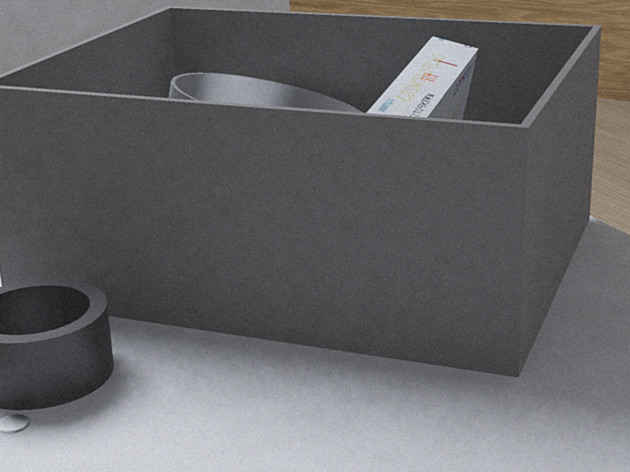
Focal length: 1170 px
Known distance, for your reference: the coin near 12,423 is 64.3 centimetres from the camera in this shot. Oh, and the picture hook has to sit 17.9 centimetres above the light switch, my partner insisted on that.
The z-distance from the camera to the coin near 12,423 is 64.3 centimetres.
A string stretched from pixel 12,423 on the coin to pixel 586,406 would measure 31.7 centimetres.
